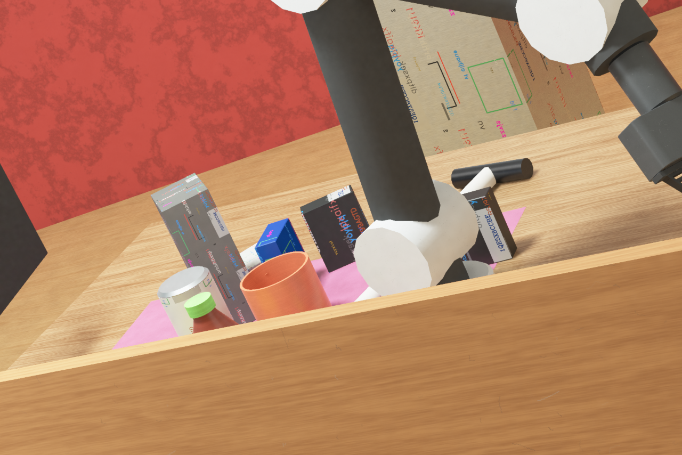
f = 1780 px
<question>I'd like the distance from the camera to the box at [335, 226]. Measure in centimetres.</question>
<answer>222 centimetres</answer>
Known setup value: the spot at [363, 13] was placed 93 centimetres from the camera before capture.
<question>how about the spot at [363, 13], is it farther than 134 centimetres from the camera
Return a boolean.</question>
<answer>false</answer>
